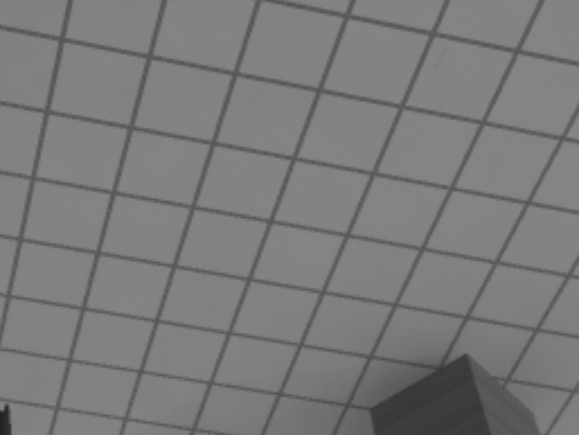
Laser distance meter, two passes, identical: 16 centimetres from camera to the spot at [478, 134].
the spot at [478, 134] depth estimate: 16 centimetres
